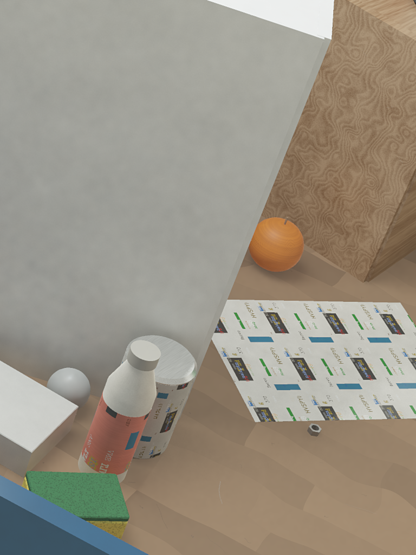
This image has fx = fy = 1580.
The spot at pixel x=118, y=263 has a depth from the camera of 158 centimeters.
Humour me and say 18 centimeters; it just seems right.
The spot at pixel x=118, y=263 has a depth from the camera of 158 centimeters.
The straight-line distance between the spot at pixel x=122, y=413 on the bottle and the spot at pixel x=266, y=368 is 33 centimeters.
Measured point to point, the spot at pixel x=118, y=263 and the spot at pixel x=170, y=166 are 13 centimeters apart.
